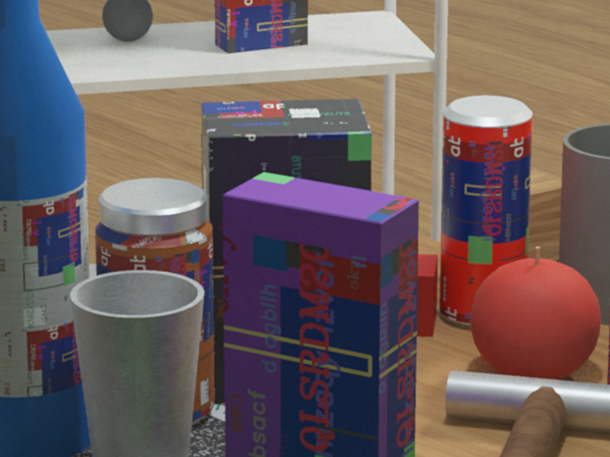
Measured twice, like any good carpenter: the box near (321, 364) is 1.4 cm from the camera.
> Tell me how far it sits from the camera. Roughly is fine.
1.4 cm can't be right. It looks like about 1.4 m.
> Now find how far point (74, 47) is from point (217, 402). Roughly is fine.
1.4 m.
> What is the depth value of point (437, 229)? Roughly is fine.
2.9 m.
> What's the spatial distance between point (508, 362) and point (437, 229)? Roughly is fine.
1.3 m.
